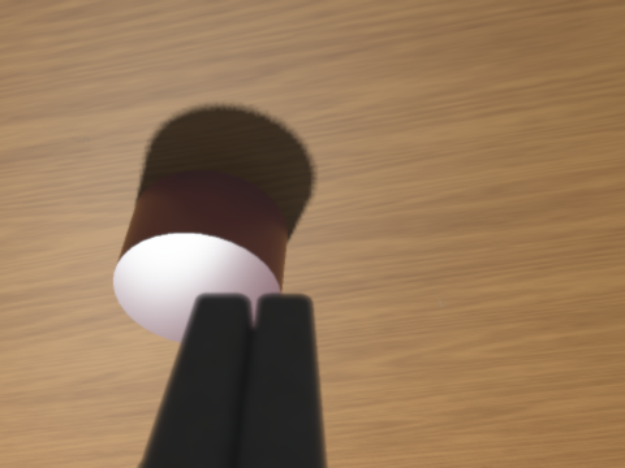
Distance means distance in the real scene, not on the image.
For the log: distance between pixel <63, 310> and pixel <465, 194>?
roughly 0.136 m

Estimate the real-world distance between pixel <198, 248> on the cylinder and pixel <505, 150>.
Looks like 0.084 m.

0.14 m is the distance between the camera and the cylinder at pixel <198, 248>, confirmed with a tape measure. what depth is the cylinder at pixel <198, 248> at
No need to estimate: it's 0.14 m.

